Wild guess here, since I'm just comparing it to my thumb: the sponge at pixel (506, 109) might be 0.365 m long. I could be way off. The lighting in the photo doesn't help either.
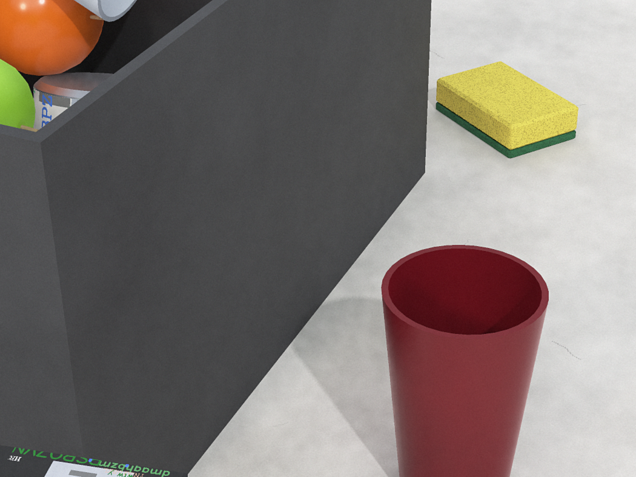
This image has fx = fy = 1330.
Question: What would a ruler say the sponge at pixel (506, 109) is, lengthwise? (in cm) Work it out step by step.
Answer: Depth ≈ 92.6 cm
Endpoints: (447, 76), (561, 142)
Apparent size = sqrt((561 - 447)^2 + (142 - 76)^2) = 132 px
True size = depth * apparent size / focal length = 92.6 * 132 / 1330 = 9.2 cm
